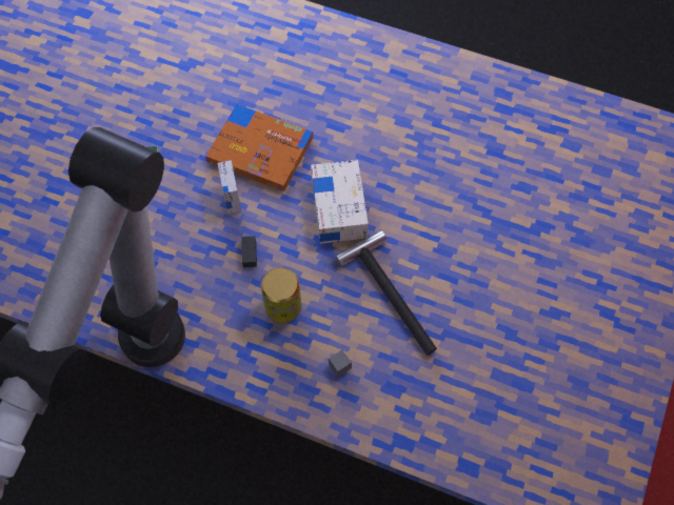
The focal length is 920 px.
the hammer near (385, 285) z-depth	1.84 meters.
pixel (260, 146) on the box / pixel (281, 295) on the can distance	0.4 meters.
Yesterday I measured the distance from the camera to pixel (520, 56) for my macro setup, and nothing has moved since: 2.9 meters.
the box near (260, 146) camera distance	1.97 meters.
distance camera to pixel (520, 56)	2.9 meters.
